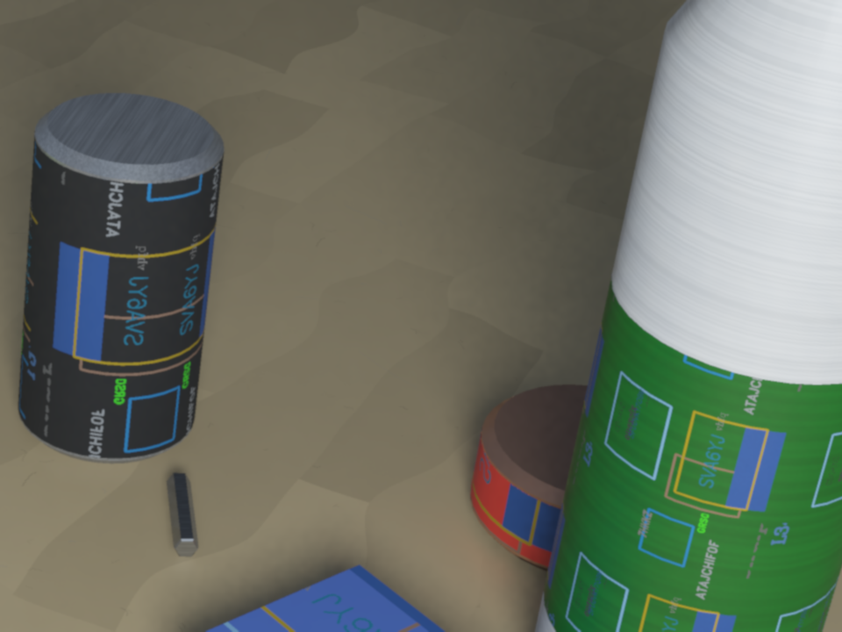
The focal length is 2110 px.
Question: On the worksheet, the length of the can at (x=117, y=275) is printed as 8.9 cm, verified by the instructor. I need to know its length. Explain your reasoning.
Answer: True size ≈ 8.9 cm (your figure)
So the length is 8.9 cm.
